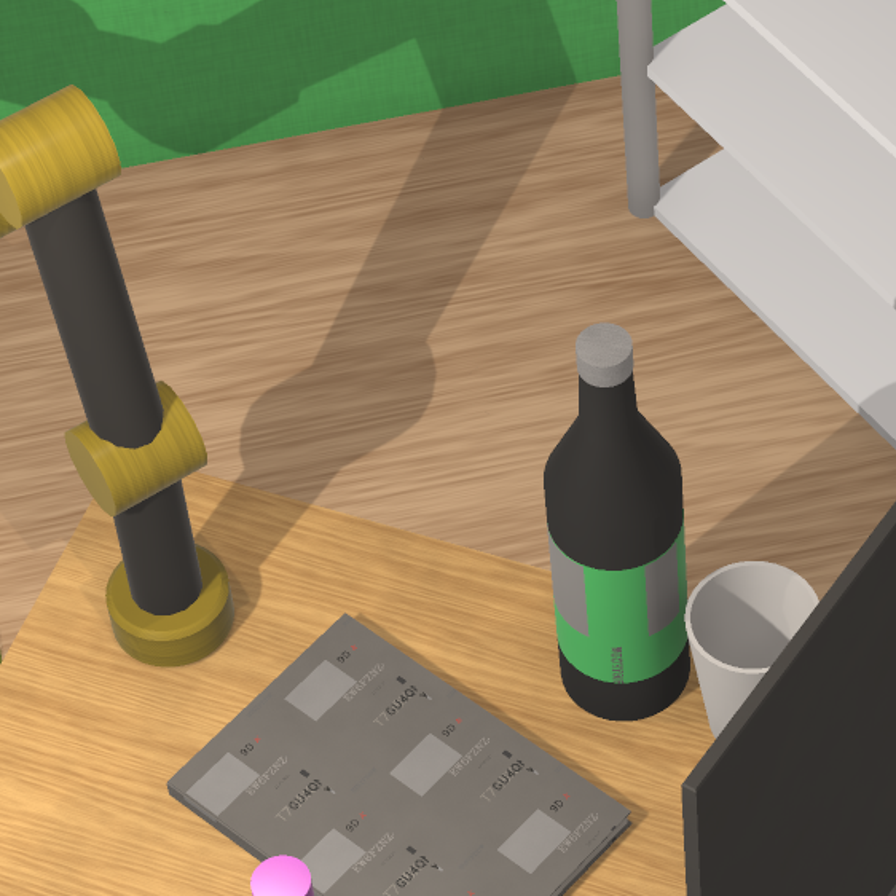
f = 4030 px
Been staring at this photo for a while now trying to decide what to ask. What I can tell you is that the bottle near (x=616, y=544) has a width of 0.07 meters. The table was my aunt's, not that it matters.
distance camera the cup 2.18 meters
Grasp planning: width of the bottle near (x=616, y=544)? 0.07 meters
